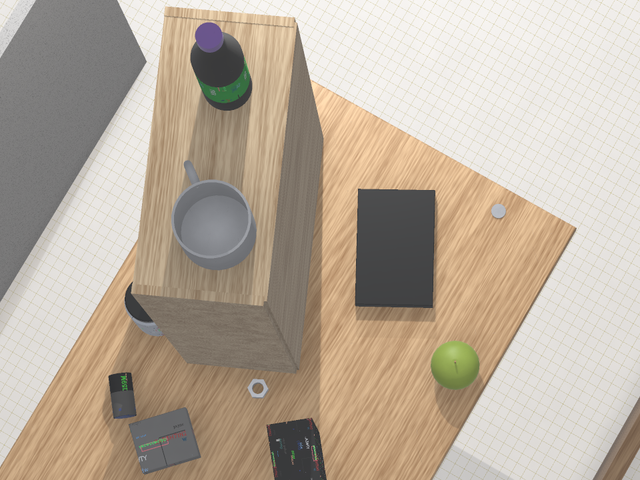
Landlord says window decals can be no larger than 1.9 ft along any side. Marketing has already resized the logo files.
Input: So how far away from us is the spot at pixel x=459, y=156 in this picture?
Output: 13.8 ft
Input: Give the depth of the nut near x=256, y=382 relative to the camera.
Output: 11.4 ft
